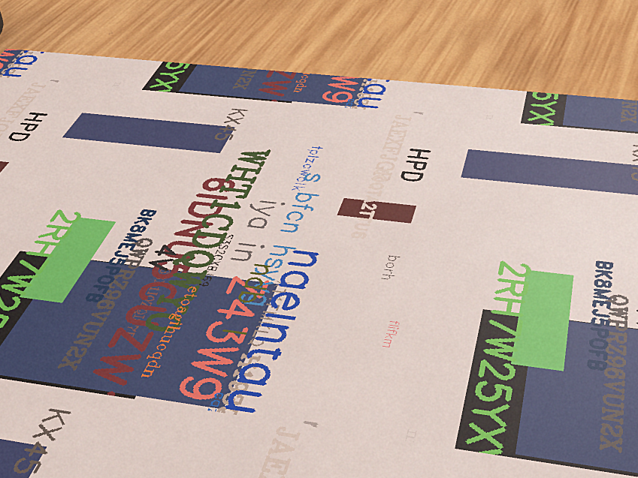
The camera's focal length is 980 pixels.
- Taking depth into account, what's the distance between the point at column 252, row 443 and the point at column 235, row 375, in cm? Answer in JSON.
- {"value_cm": 1.5}
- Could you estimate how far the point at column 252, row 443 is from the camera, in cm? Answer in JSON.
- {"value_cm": 16}
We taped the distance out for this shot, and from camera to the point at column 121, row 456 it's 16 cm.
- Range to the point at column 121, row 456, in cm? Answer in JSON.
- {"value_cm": 16}
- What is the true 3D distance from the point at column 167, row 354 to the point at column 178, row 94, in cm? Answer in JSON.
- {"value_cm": 8.8}
